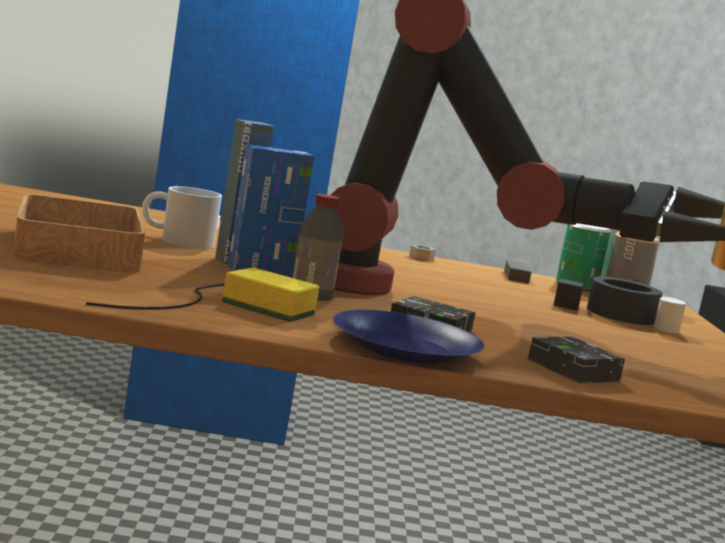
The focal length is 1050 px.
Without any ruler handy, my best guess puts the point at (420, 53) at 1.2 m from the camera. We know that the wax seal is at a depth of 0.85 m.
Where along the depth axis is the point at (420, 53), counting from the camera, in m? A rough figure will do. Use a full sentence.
The point at (420, 53) has a depth from the camera of 1.4 m.
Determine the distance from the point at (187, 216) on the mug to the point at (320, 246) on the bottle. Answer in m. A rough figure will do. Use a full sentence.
A string stretched from the point at (187, 216) on the mug to the point at (320, 246) on the bottle would measure 0.3 m.
